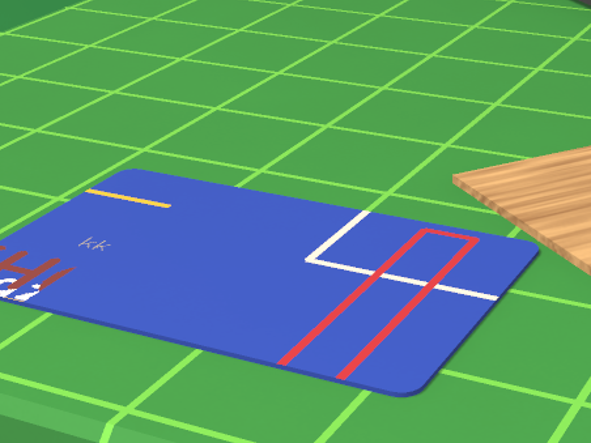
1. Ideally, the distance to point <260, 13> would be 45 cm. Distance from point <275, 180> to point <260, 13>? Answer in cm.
roughly 12 cm
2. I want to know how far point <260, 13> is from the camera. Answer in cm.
roughly 37 cm
